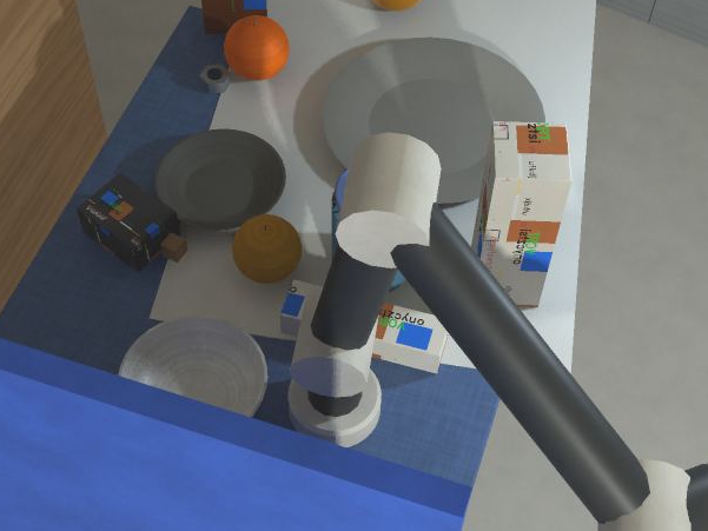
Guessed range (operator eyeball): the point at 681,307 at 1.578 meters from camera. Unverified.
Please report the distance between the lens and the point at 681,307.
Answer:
2.113 meters.
